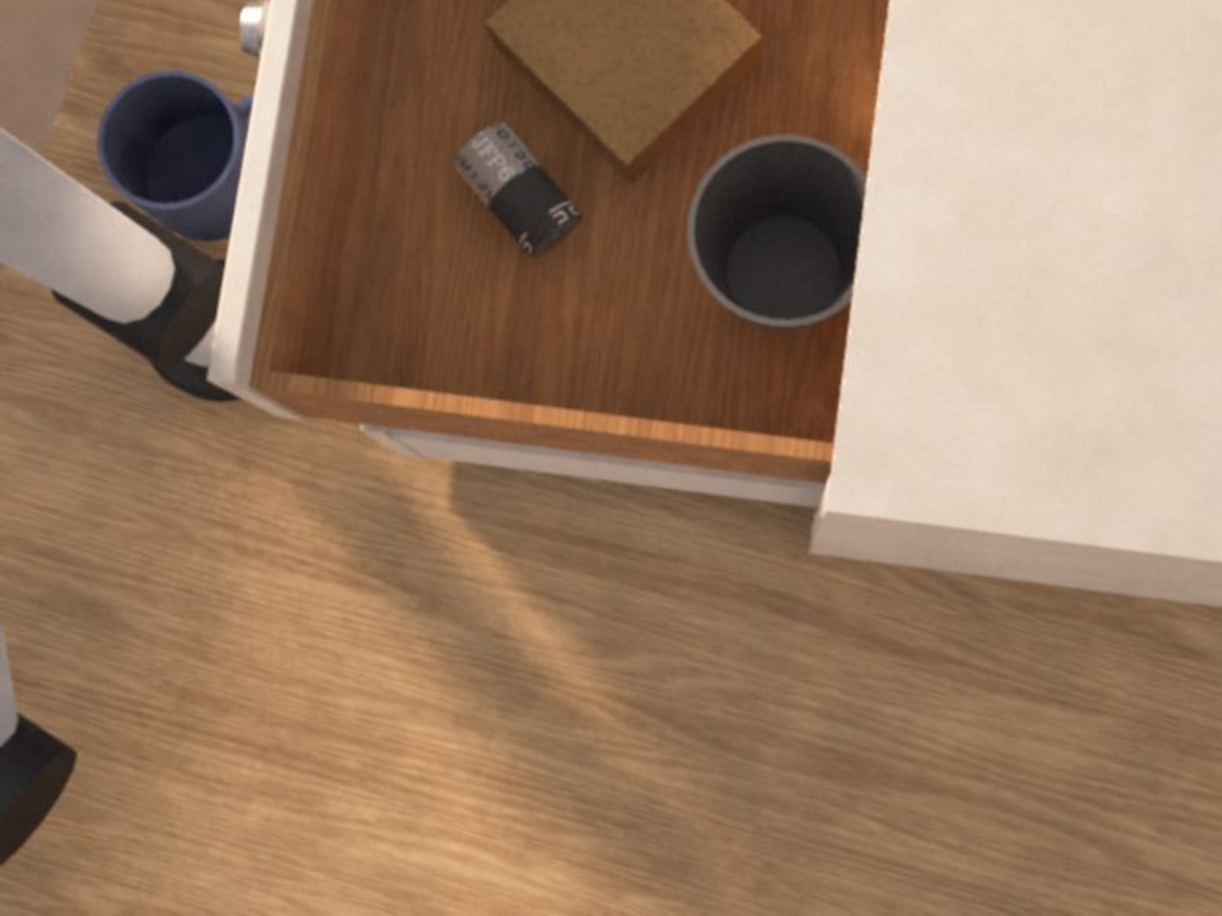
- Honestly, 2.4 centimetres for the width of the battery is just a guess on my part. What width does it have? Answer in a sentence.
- I'd put it at 3.2 centimetres.
